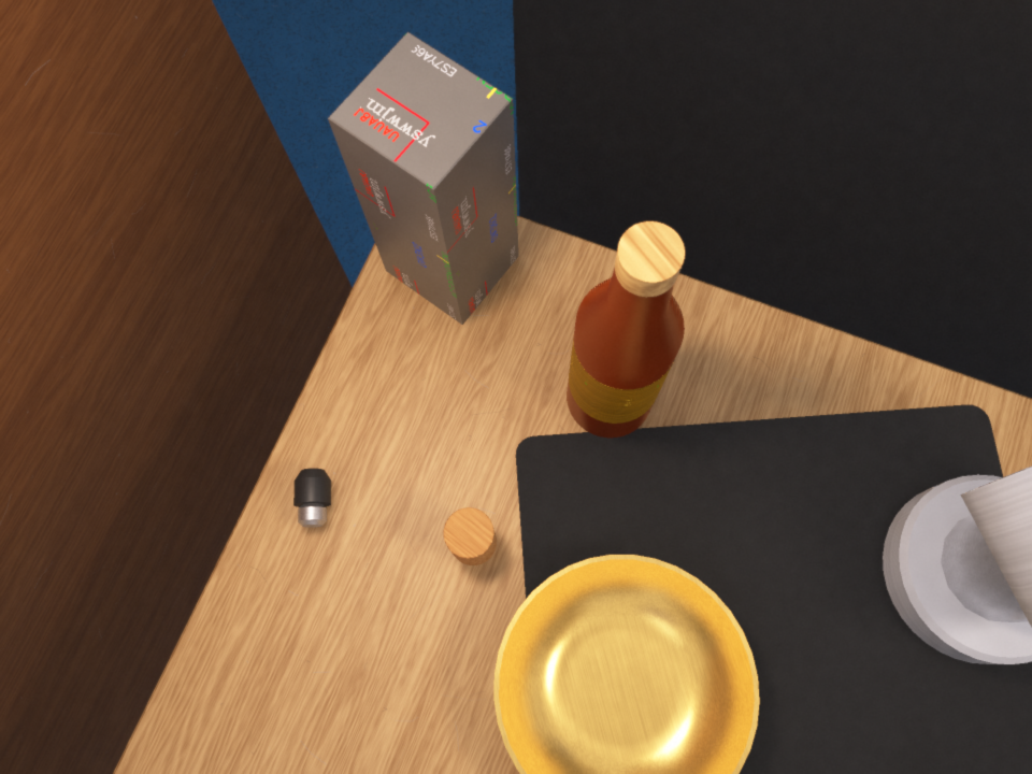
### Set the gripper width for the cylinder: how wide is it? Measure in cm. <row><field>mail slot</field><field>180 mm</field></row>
My estimate is 3cm.

